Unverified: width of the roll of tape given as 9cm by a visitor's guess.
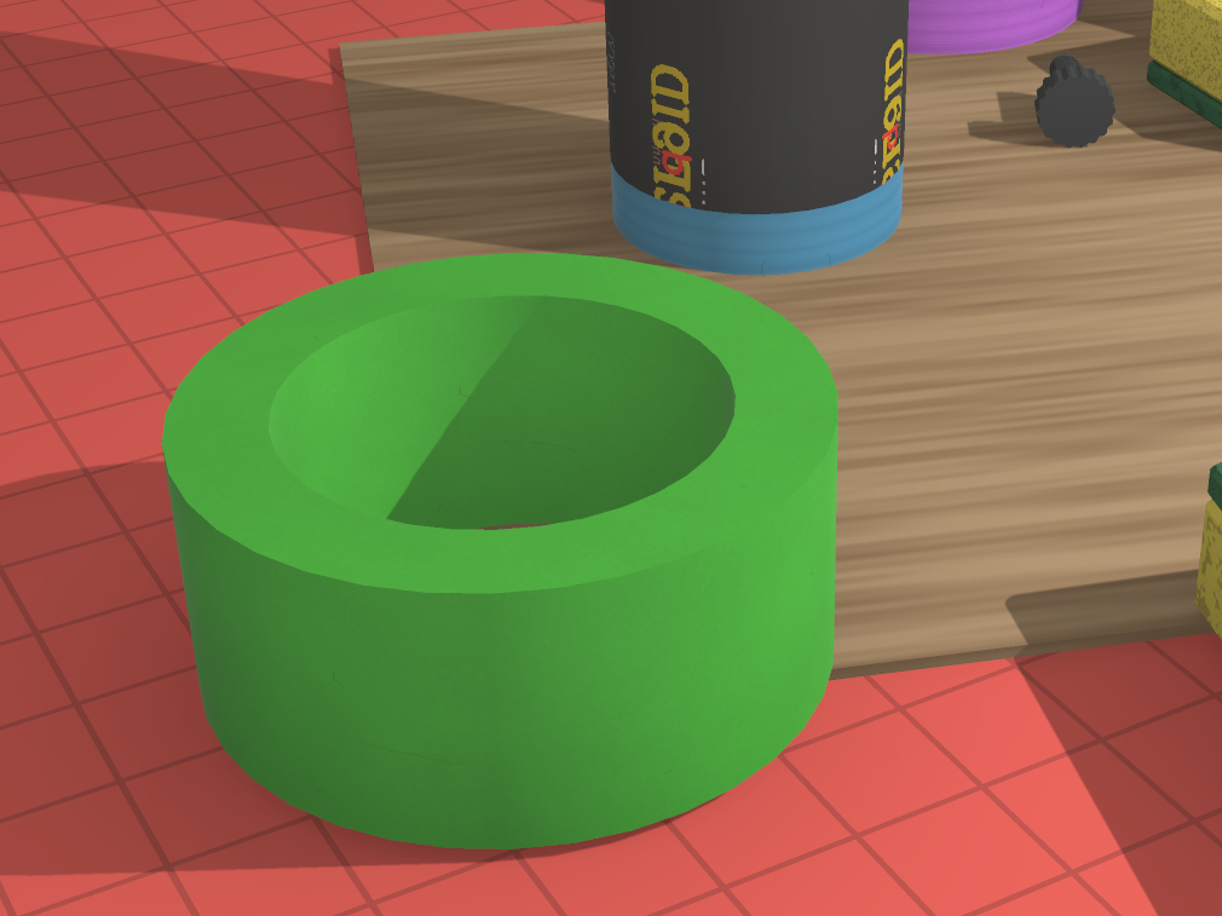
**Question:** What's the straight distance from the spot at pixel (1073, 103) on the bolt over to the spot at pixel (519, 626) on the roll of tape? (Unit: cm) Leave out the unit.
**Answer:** 28.7

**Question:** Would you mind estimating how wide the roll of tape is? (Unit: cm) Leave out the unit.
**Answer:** 10.4

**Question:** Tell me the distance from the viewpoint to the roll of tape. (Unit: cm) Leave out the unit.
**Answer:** 34.9

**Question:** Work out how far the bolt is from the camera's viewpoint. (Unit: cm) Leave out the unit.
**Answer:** 58.6

